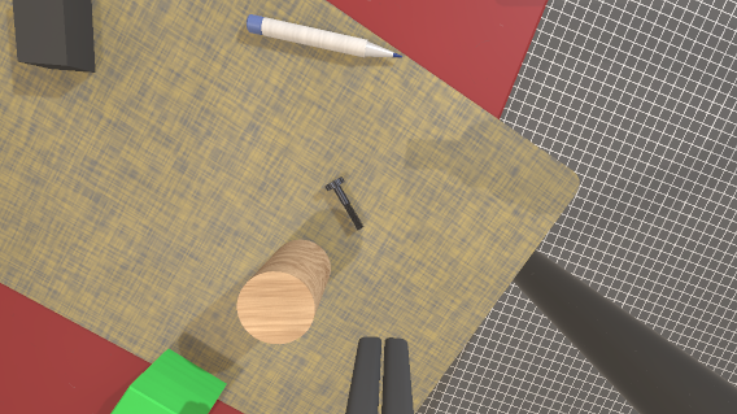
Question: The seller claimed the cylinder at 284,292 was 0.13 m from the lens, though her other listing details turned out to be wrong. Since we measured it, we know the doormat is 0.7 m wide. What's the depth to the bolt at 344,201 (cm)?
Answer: 22

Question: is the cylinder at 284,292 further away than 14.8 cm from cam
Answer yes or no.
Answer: Yes

